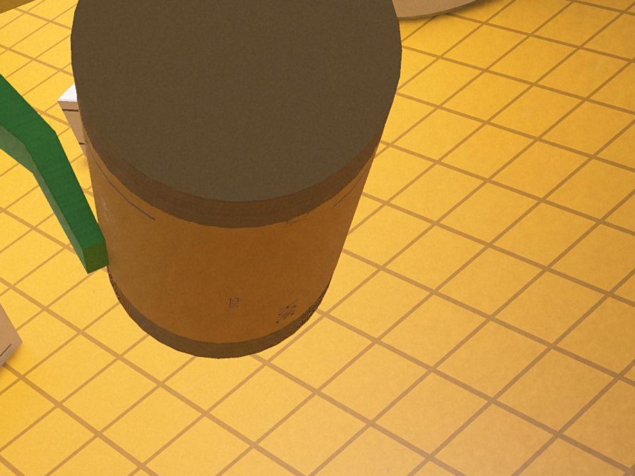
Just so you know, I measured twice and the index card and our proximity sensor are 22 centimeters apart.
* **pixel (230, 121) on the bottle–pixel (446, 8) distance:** 60 centimeters
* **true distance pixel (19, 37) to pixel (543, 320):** 52 centimeters
